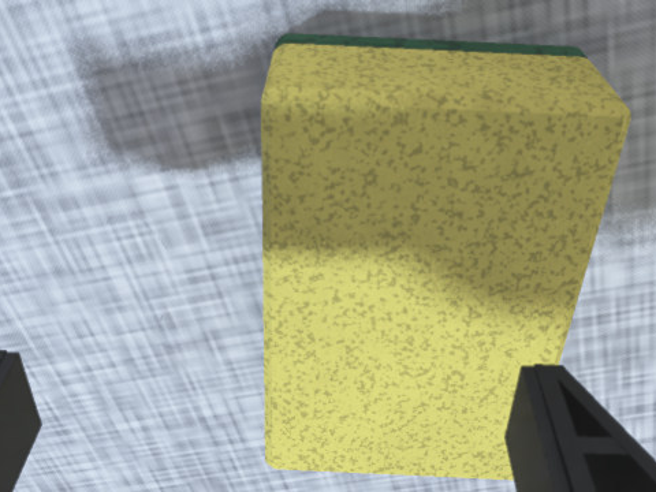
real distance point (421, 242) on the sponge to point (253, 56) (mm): 57
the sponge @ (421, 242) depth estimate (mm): 148
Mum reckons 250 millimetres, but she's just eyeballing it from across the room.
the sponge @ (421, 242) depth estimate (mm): 148
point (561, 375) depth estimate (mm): 111
